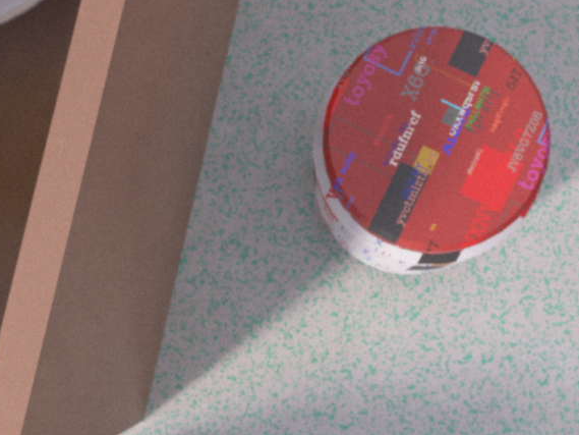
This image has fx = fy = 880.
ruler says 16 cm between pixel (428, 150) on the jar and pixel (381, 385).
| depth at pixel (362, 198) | 36.8 cm |
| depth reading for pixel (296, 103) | 49.5 cm |
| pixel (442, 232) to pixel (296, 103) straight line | 15.9 cm |
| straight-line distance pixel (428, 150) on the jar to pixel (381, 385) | 16 cm |
